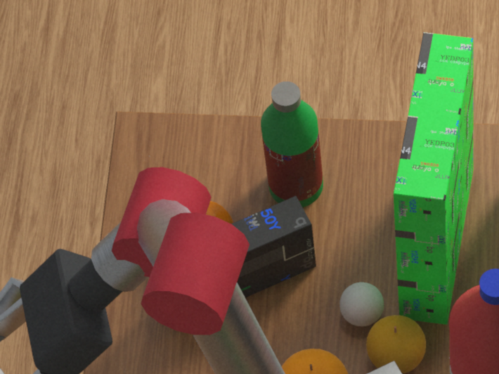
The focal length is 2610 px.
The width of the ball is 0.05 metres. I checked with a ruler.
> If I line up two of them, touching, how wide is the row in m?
0.1
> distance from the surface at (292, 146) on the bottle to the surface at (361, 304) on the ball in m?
0.2
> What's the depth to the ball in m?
2.99
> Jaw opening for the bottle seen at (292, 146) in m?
0.06
